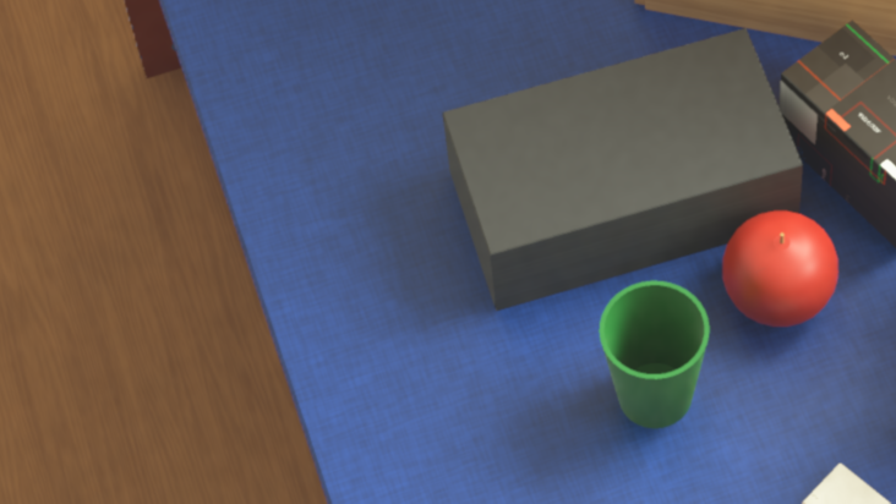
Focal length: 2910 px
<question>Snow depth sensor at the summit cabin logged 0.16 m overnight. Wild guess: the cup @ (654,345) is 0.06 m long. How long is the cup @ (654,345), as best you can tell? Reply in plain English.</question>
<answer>I make the cup @ (654,345) about 0.1 m.</answer>
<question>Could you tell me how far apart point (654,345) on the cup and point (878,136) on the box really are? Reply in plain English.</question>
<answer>They're about 0.2 m apart.</answer>
